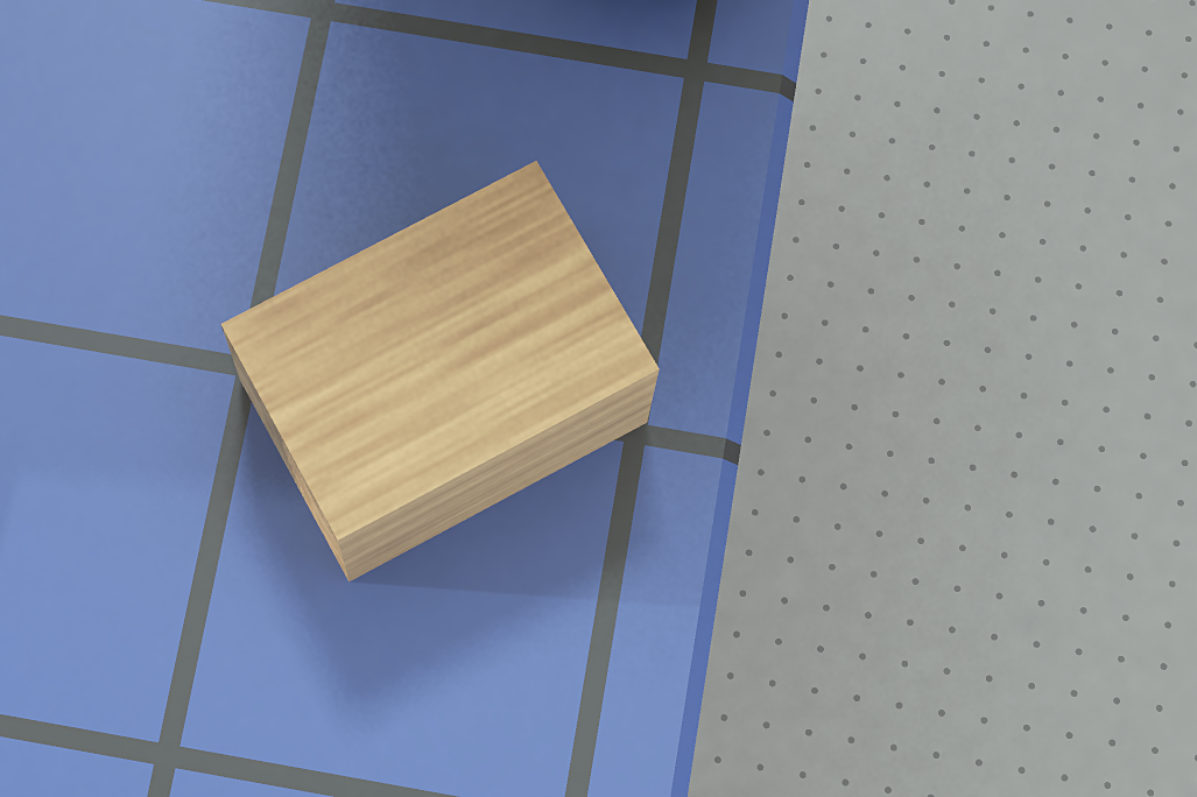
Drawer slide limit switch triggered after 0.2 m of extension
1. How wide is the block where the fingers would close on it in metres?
0.041
